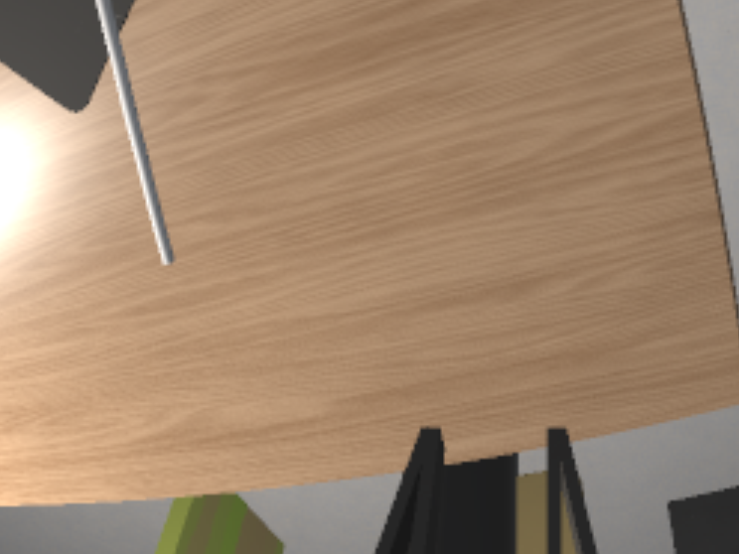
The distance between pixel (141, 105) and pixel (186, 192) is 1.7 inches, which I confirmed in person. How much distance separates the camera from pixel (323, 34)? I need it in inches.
10.4 inches from the camera.
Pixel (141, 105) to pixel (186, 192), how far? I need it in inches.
1.7 inches
